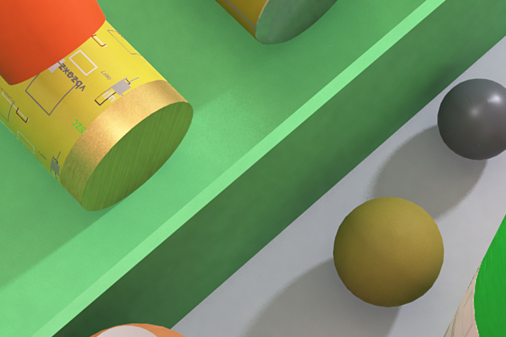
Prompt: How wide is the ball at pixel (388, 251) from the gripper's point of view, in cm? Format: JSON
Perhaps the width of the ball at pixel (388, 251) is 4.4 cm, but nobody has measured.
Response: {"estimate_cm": 5}

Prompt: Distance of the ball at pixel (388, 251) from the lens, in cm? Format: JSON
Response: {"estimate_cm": 65.6}

